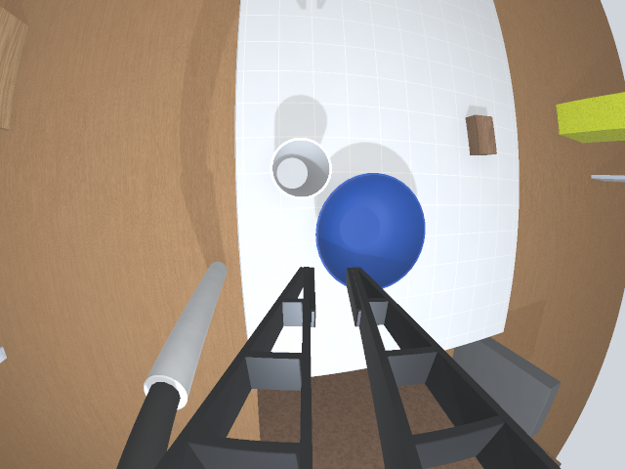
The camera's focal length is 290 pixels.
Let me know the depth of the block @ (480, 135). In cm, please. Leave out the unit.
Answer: 48.1
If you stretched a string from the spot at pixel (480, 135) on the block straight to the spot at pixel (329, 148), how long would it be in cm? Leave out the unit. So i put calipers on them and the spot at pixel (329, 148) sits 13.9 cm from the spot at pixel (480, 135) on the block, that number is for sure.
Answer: 13.9
